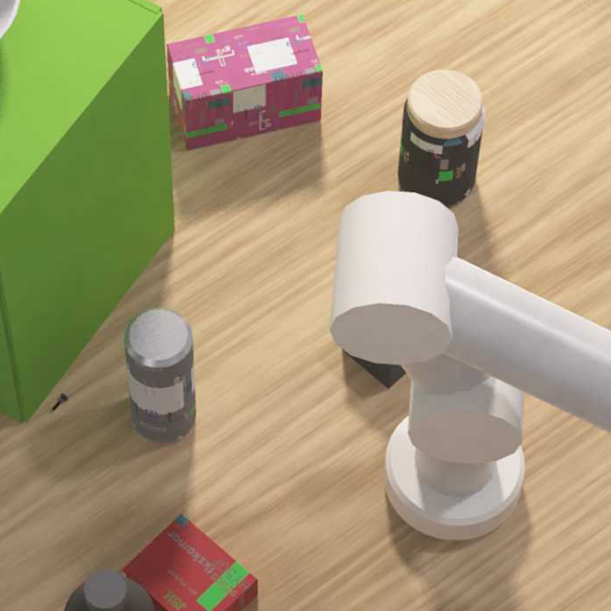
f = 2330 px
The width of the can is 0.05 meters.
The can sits 1.74 meters from the camera.
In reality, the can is 0.05 meters wide.
